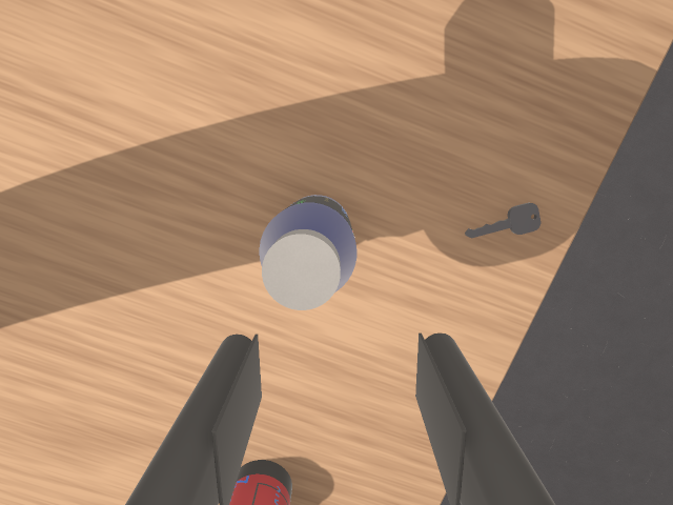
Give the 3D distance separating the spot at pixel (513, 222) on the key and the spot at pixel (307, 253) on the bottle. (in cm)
It's about 17.7 centimeters.

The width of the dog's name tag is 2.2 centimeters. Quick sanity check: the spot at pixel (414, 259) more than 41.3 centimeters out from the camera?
No.

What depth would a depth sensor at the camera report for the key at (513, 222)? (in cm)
The camera is 26.4 centimeters from the key at (513, 222).

